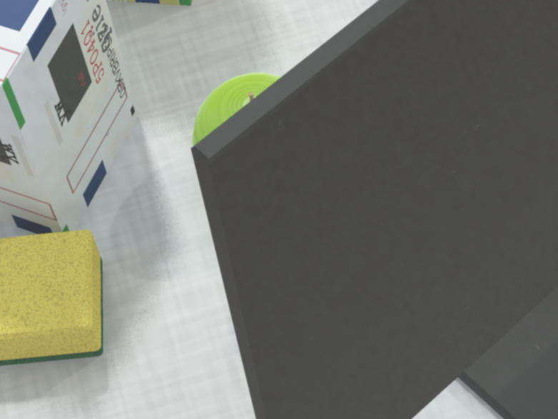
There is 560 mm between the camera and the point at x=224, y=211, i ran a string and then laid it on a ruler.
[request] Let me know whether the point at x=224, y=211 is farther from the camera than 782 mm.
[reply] No.
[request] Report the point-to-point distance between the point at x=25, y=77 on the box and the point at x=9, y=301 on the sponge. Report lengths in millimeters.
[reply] 167
